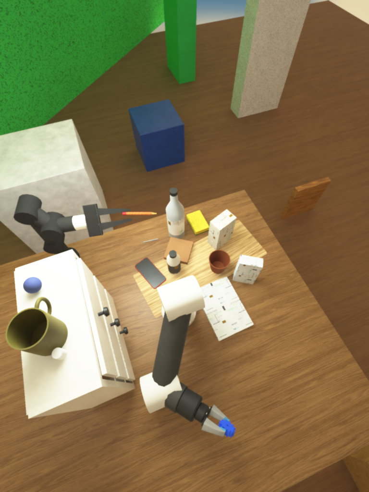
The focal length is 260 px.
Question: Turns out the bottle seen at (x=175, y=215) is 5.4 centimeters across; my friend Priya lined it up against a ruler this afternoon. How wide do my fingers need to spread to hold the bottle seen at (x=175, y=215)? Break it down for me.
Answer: Actual size ≈ 5.4 cm (as stated)
Answer: 5.4 cm
